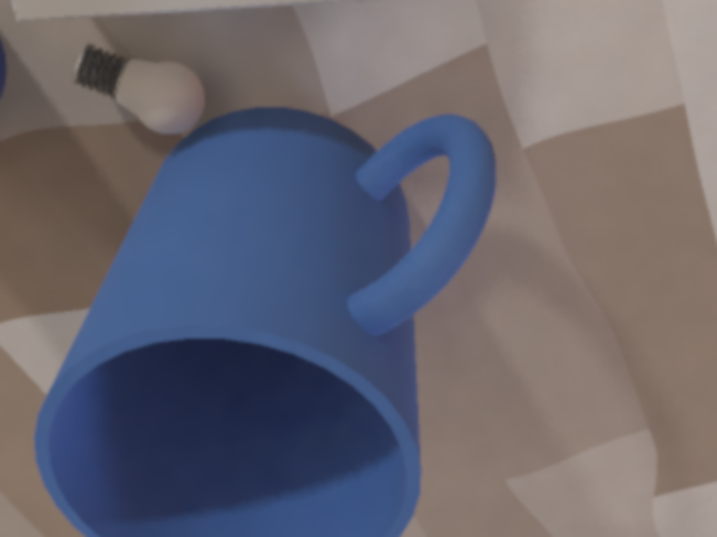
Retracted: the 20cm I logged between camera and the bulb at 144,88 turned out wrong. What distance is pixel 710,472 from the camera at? 30.7cm.
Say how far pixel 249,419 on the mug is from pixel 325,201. 7.7cm.
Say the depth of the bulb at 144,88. 21.2cm.
